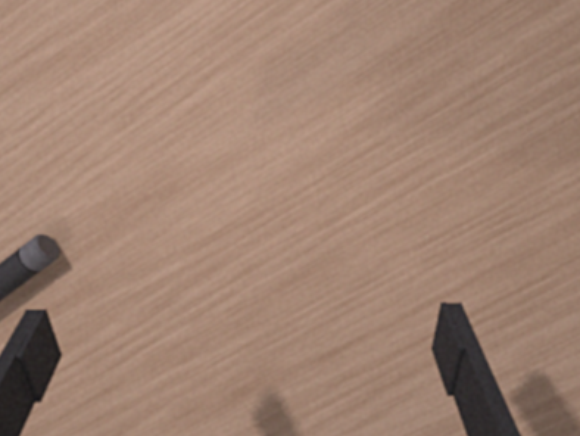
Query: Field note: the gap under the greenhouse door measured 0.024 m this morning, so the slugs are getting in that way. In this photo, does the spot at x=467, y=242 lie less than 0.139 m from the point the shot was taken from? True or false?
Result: False.
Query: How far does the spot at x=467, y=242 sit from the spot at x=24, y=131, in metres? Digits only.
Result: 0.203
